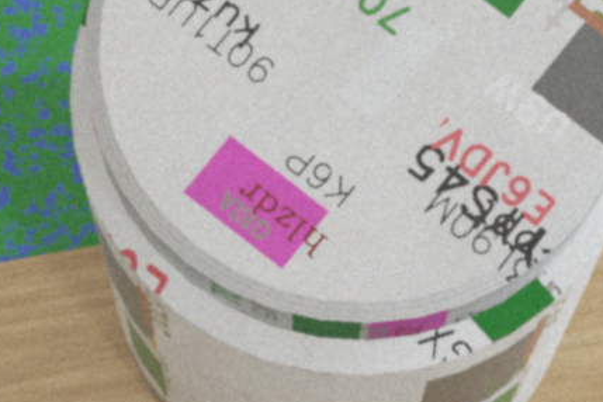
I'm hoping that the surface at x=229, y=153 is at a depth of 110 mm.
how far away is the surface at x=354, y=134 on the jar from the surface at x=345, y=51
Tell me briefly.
Roughly 10 mm.
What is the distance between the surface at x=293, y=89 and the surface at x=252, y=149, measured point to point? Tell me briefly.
Approximately 9 mm.
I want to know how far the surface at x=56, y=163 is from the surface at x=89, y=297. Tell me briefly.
Around 24 mm.
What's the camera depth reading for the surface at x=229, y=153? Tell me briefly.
Maybe 351 mm.
